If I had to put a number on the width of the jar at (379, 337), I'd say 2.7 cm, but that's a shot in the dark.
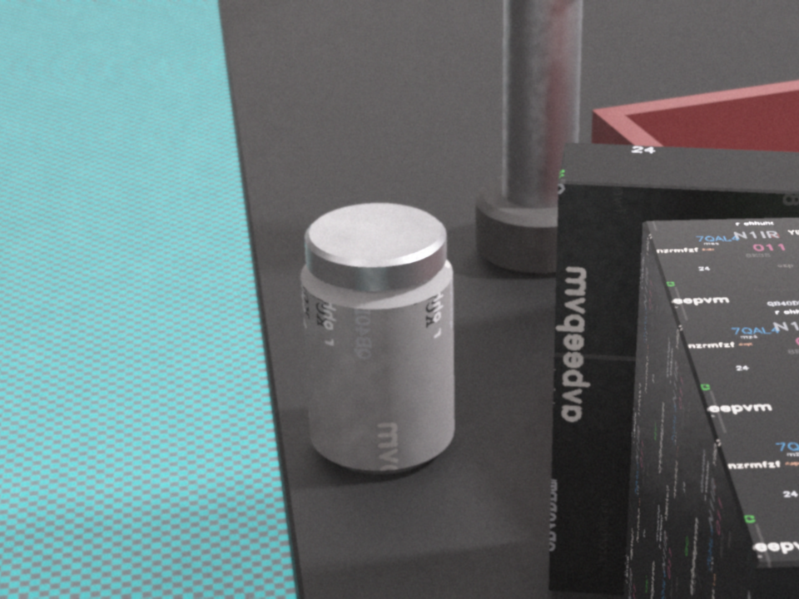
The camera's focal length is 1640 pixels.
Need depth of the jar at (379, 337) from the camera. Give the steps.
Actual span: about 6.3 cm
Edges: (304, 340), (452, 337)
Span in pixels = sqrt((452 - 304)^2 + (340 - 337)^2) = 148 px
Depth = focal length * actual span / span in pixels = 1640 * 6.3 / 148 = 69.8 cm
